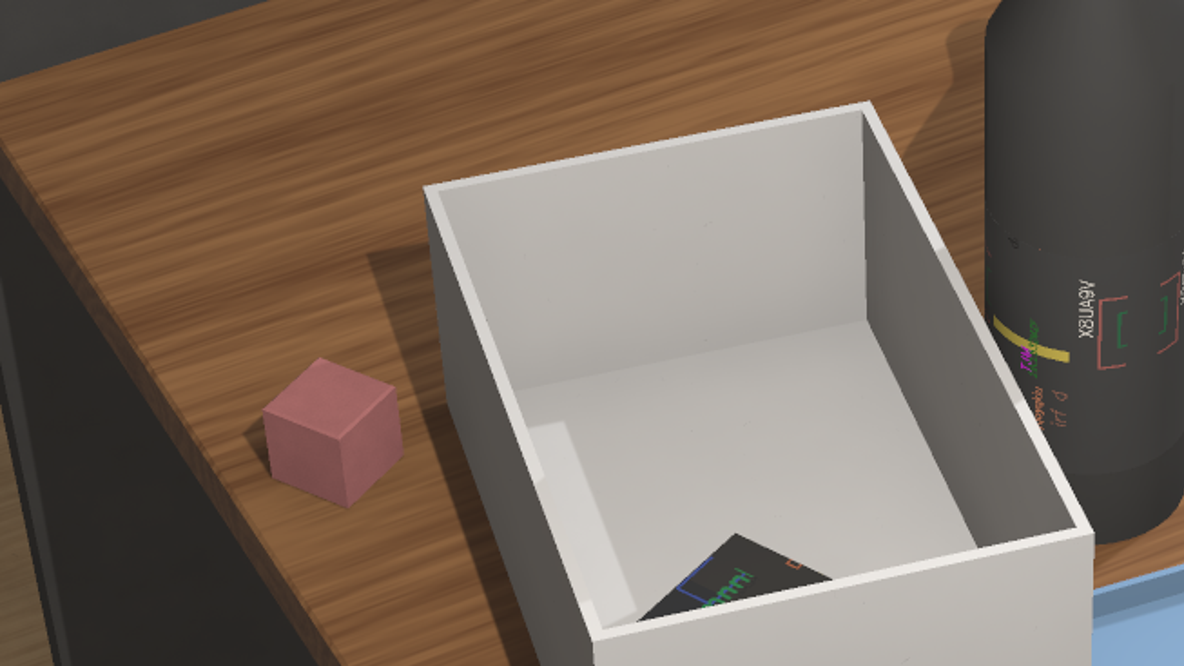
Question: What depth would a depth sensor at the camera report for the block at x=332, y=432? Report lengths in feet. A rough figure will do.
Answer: About 6 ft

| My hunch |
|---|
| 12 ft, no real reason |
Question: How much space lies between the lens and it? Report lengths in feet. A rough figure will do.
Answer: About 6 ft

